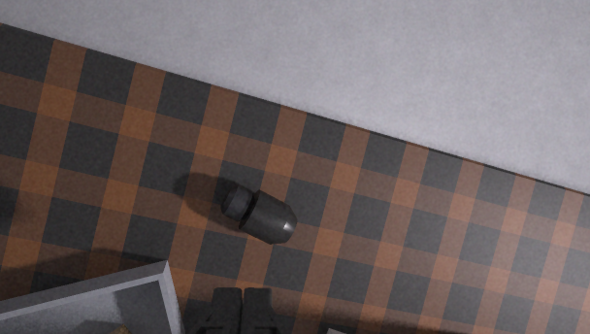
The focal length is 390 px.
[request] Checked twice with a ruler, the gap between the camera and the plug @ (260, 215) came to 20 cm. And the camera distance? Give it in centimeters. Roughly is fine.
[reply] 20
